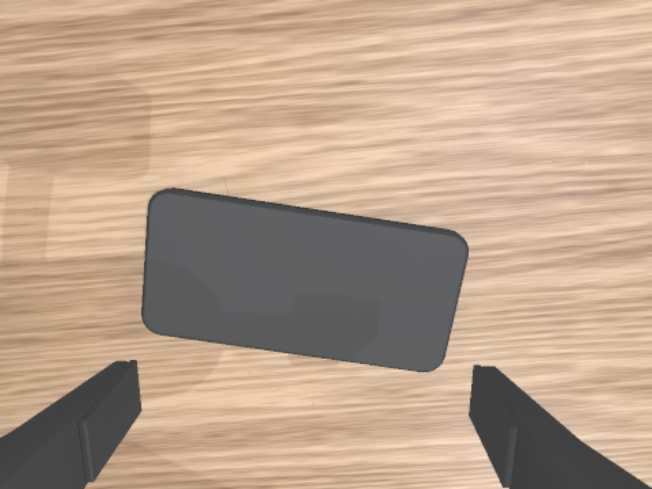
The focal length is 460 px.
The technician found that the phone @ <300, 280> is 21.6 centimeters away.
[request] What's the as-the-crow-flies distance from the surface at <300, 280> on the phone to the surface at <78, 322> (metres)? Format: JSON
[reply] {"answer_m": 0.115}
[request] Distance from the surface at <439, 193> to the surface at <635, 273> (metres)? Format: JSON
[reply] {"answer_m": 0.104}
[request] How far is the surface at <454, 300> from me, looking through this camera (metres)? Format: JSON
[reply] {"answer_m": 0.217}
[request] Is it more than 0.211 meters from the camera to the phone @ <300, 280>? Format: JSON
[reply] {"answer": true}
